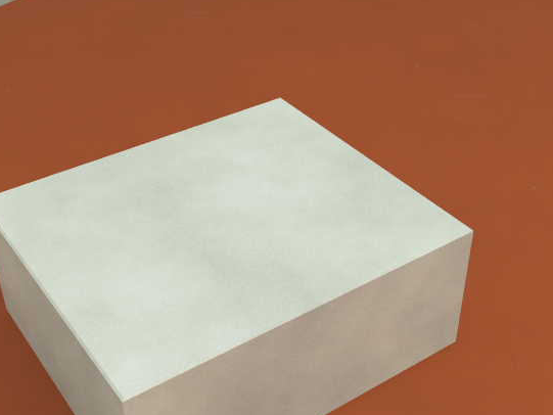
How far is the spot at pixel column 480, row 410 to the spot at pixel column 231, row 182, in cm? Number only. 12.1
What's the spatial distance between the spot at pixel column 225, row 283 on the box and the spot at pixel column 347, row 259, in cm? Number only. 4.1
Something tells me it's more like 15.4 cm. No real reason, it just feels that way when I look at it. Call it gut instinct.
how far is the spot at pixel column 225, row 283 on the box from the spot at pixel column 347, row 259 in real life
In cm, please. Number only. 4.1
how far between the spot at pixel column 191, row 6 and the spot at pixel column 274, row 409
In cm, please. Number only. 37.9
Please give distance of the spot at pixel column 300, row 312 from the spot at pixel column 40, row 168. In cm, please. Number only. 21.4
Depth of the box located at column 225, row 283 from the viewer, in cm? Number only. 27.3
